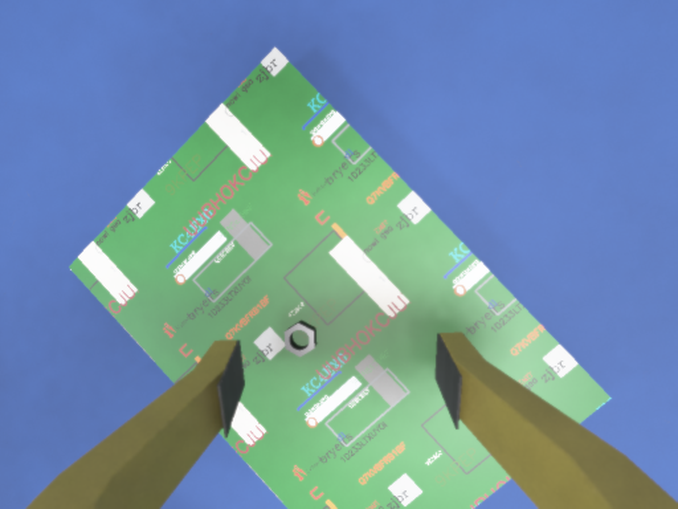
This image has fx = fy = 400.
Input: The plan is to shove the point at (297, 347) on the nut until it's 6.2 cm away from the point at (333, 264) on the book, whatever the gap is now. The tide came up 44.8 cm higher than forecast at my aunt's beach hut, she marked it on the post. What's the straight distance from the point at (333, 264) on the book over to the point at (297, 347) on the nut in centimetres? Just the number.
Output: 4
